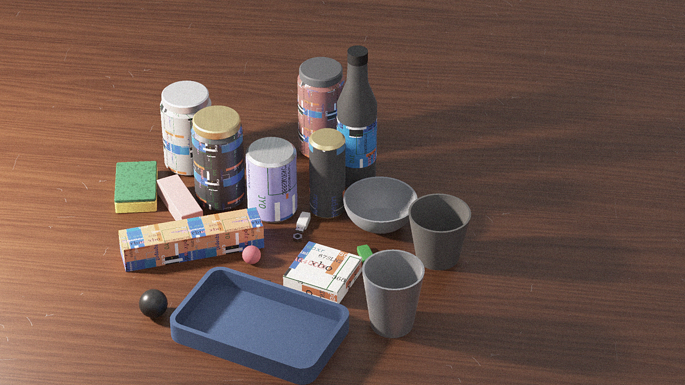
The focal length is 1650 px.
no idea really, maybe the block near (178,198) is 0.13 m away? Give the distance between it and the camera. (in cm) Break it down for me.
Actual size ~ 4.1 cm
Endpoints: (166, 206), (189, 191)
Apparent size = sqrt((189 - 166)**2 + (206 - 191)**2) = 27 px
Depth = focal length * actual size / apparent size = 1650 * 4.1 / 27 = 250.6 cm
